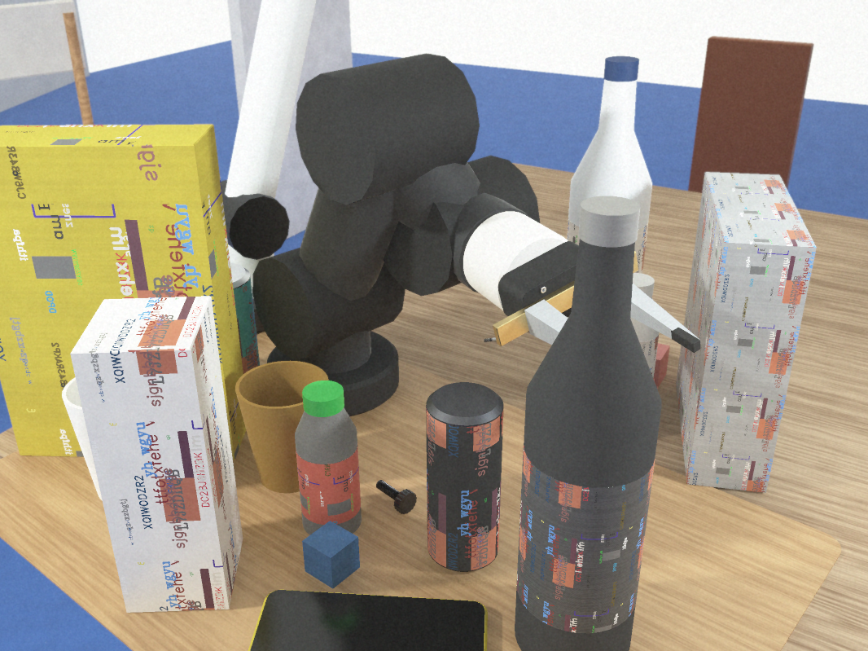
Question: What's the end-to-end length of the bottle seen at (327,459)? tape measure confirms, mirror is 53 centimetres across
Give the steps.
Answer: Distance from the camera ≈ 66.7 cm
Edges: (322, 380), (331, 521)
Size in pixels = sqrt((331 - 322)^2 + (521 - 380)^2) = 141 px
Focal length ≈ 900 px
Real size = distance from the camera * size in pixels / focal length = 66.7 * 141 / 900 = 10.4 cm
